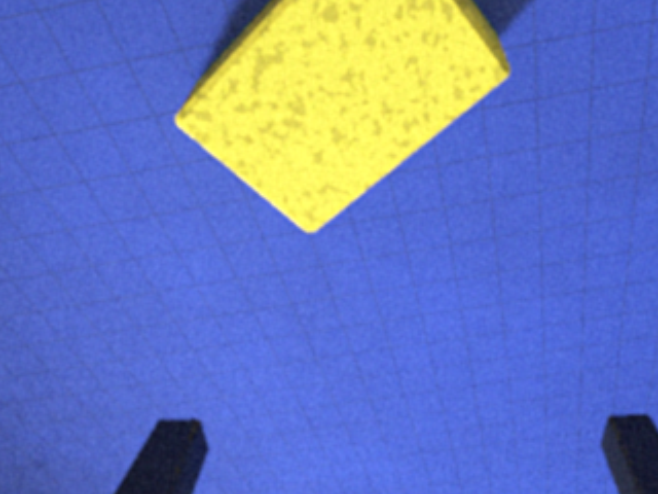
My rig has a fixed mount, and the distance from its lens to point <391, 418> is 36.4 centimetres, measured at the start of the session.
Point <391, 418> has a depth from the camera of 36.4 centimetres.
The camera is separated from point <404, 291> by 29.9 centimetres.
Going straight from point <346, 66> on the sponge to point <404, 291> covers 13.1 centimetres.
